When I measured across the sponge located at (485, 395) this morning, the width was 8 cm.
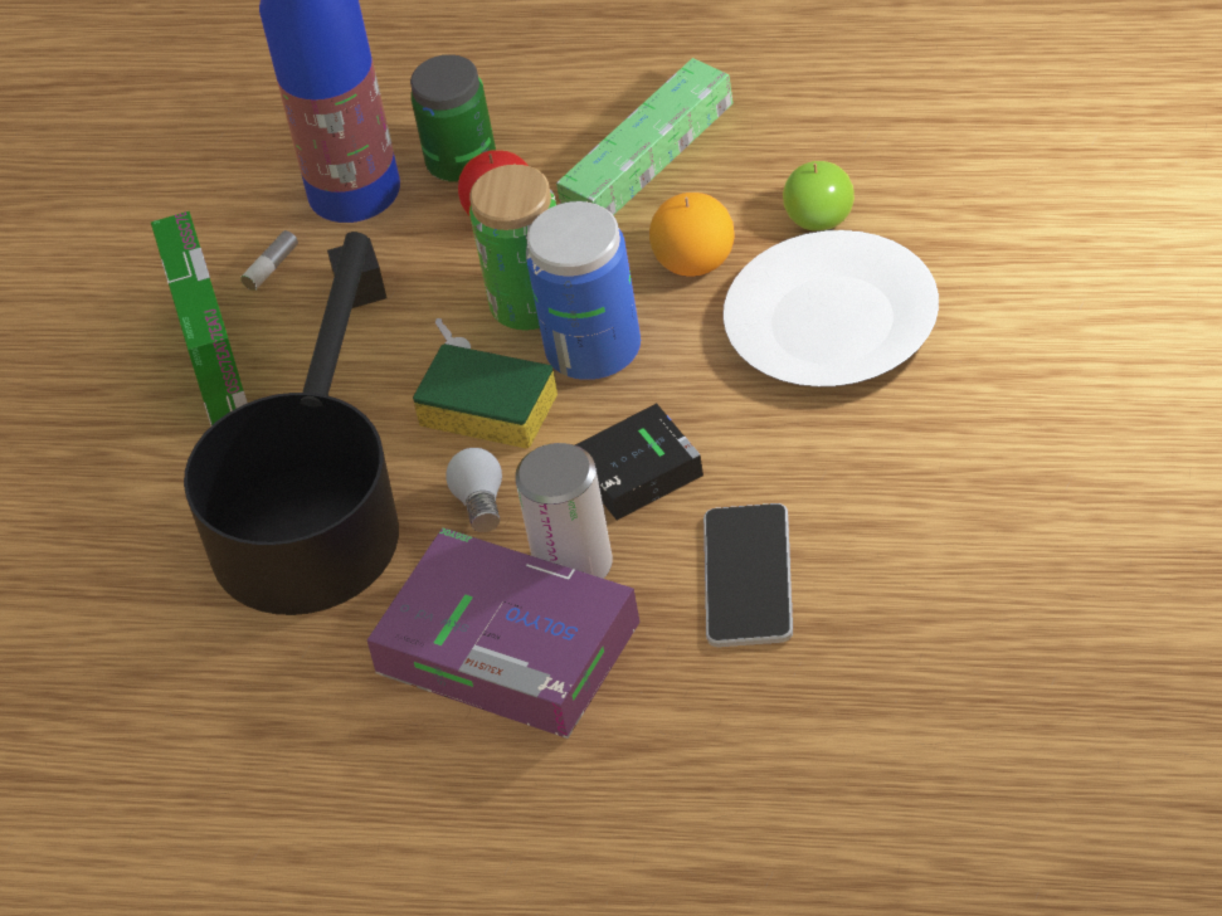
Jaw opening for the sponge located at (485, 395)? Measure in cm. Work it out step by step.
Actual span = 8.0 cm (your figure)
There's nothing to calculate: the width is 8.0 cm.
